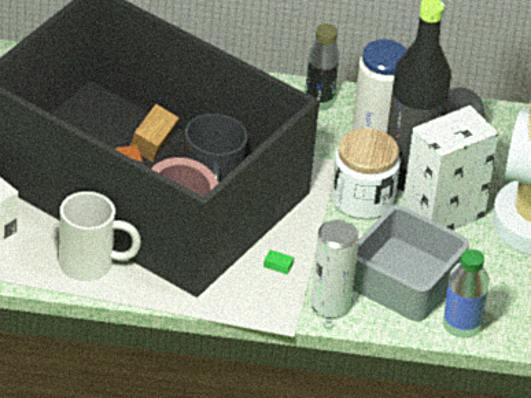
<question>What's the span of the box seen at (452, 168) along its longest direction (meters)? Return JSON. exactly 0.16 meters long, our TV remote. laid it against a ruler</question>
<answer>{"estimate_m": 0.16}</answer>
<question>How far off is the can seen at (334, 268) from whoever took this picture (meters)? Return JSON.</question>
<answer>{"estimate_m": 3.99}</answer>
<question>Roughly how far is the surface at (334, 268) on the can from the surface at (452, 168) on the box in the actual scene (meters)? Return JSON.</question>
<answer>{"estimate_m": 0.23}</answer>
